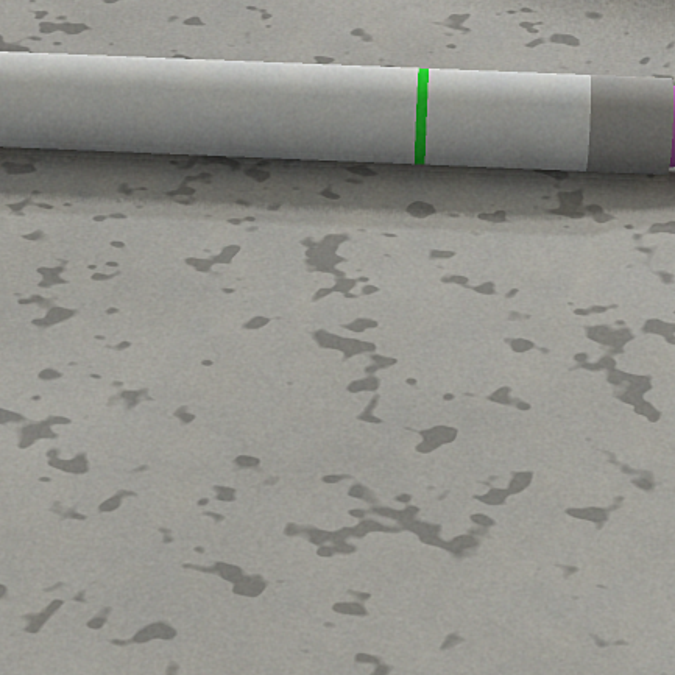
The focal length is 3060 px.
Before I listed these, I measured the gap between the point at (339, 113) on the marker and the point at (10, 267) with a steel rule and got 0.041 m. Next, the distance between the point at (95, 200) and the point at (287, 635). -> 0.082 m
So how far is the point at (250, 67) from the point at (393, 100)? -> 0.016 m
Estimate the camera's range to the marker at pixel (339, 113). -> 0.328 m
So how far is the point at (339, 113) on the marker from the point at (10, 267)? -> 0.041 m
